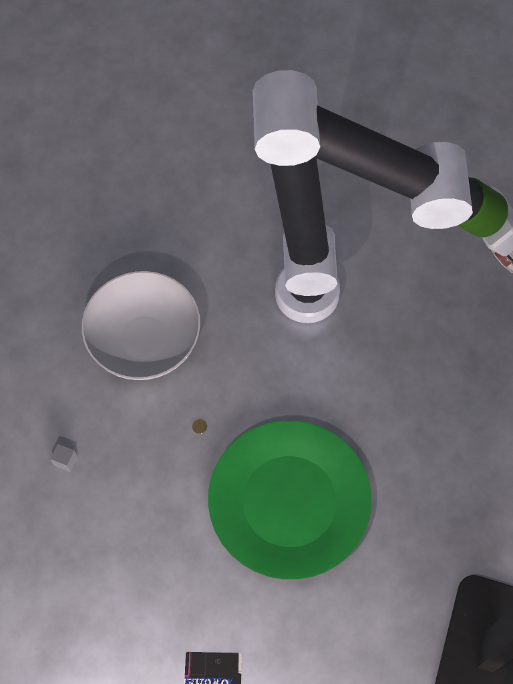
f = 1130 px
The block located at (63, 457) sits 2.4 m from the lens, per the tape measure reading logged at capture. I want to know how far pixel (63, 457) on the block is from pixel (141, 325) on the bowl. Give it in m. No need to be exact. ~0.4 m
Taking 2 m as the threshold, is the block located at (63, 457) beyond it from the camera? yep
